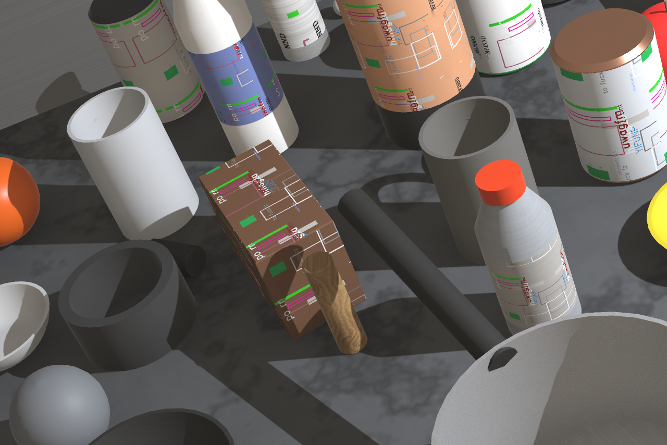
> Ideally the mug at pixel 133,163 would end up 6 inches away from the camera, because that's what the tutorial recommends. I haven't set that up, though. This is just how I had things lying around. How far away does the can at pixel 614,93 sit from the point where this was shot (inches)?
About 40.8 inches.
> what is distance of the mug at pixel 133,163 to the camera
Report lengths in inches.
About 46.5 inches.
